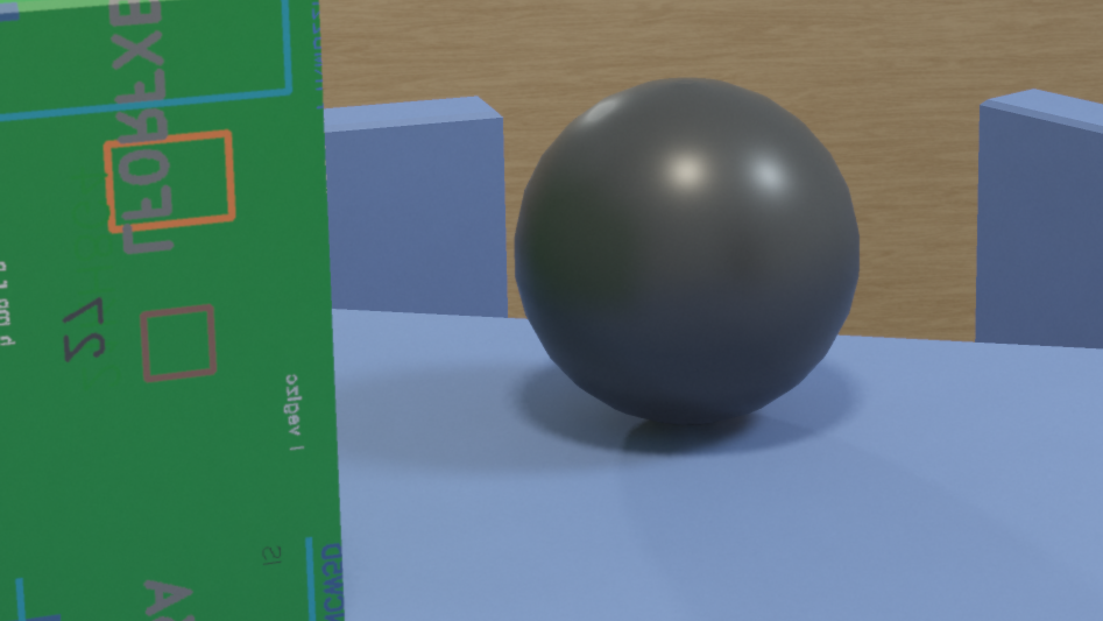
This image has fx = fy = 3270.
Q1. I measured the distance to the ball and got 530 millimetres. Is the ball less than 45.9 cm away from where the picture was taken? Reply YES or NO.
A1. NO

